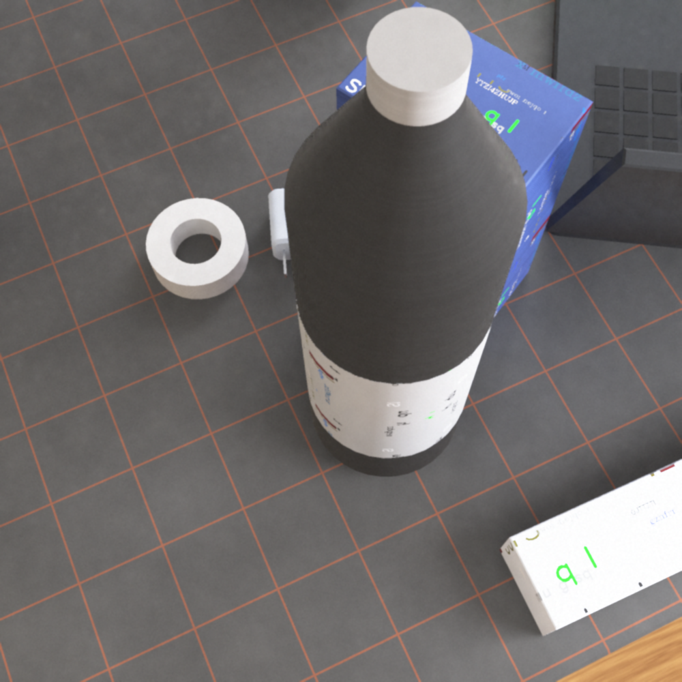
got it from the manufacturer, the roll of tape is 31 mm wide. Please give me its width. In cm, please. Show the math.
True size ~ 3.1 cm, as given
No estimate is needed, so the answer is 3.1 cm.
